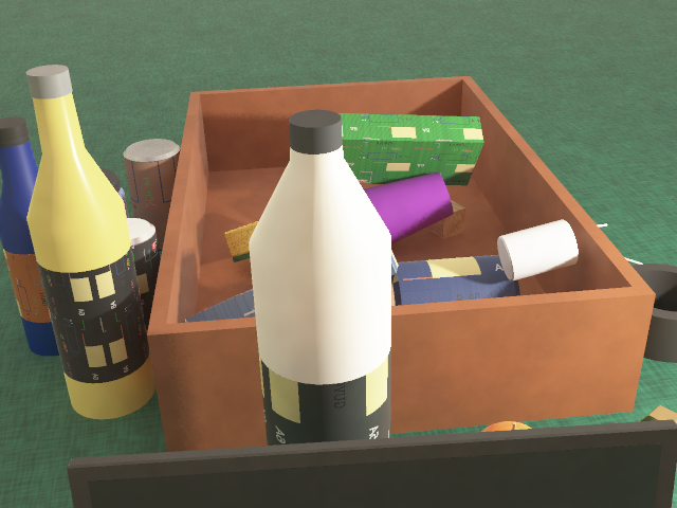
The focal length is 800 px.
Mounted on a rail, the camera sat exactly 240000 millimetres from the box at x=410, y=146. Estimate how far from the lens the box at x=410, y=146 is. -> Roughly 903 millimetres. The 240000 millimetres figure must have the wrong number or unit.
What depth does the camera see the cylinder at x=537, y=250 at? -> 713 millimetres.
